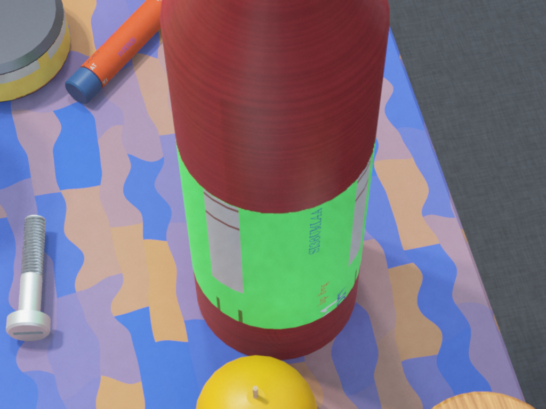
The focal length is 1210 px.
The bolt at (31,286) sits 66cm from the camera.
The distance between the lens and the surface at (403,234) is 69.5cm.
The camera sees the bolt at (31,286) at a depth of 66cm.
